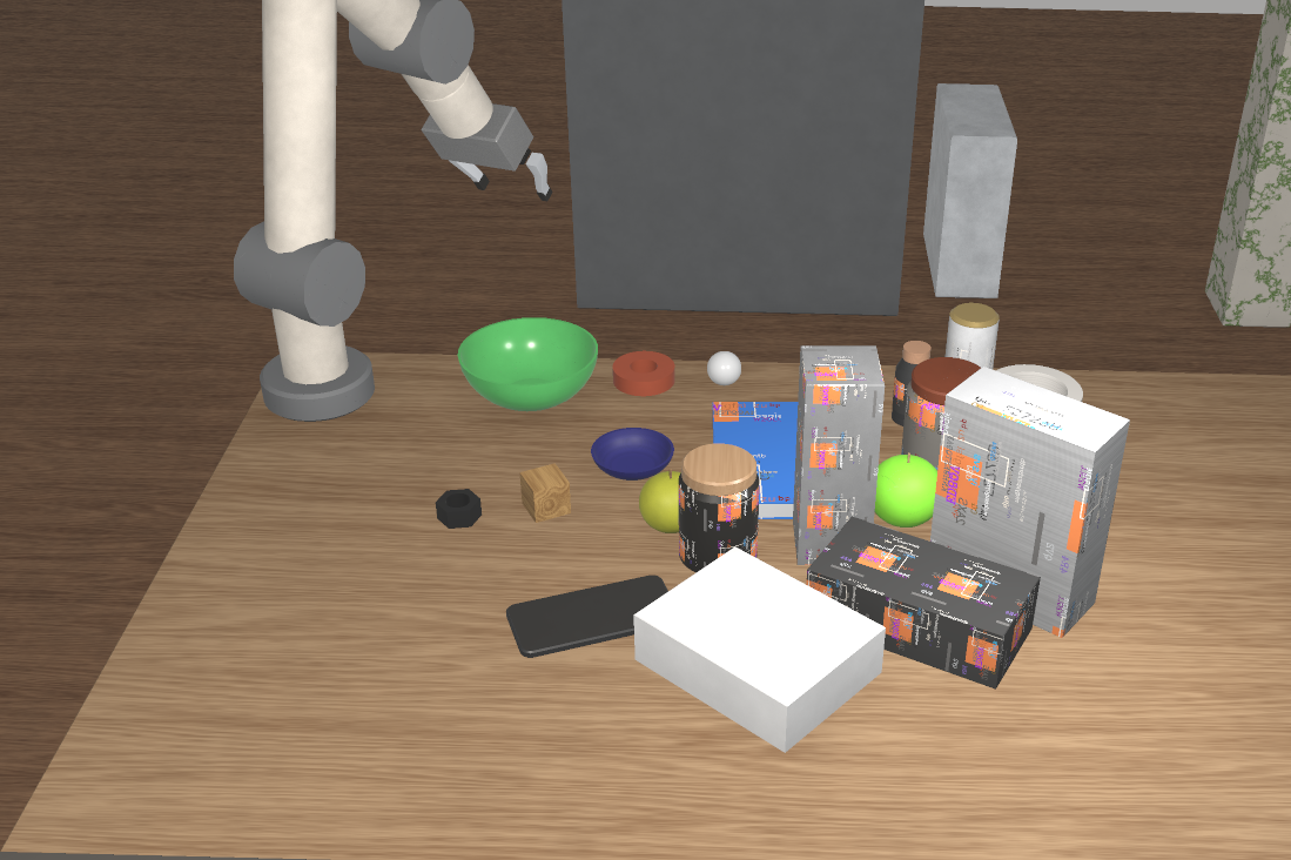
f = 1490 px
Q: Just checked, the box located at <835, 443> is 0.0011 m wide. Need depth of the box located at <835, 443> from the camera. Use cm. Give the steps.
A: 0.0011 m can't be right, so I'll go by the picture.
Real size ~ 7.6 cm
Opposite edges: (795, 453), (877, 457)
Apparent size = sqrt((877 - 795)**2 + (457 - 453)**2) = 82 px
Distance from the camera = focal length * real size / apparent size = 1490 * 7.6 / 82 = 138.1 cm
